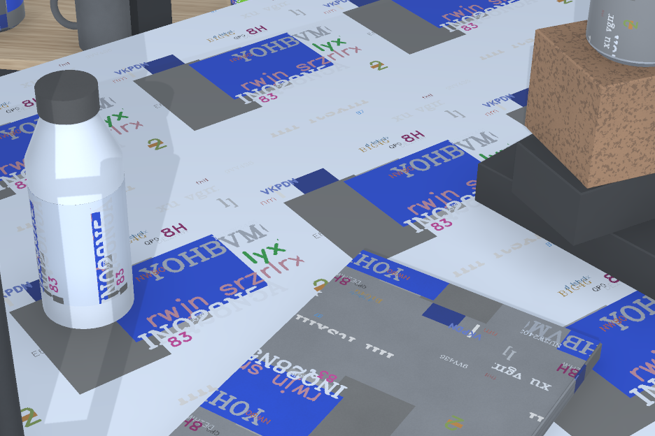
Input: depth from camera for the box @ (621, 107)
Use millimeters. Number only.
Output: 697
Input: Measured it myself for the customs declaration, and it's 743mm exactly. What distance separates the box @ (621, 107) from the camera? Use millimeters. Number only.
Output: 743
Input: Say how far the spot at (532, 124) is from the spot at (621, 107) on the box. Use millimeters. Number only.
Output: 77
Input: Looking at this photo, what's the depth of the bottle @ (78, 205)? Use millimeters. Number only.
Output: 716
